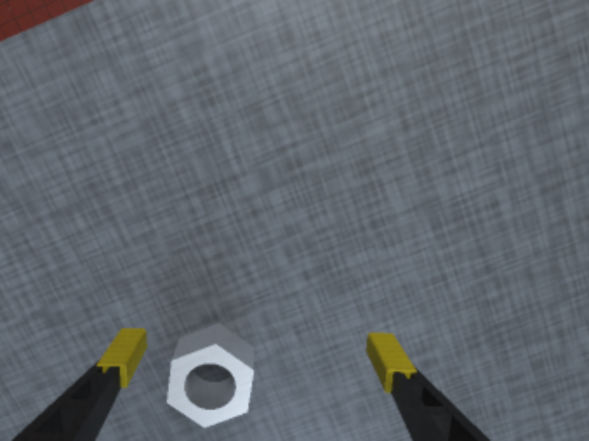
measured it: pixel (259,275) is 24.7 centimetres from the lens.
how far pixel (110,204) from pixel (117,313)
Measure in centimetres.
7.4 centimetres
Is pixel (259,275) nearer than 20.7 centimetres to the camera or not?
No
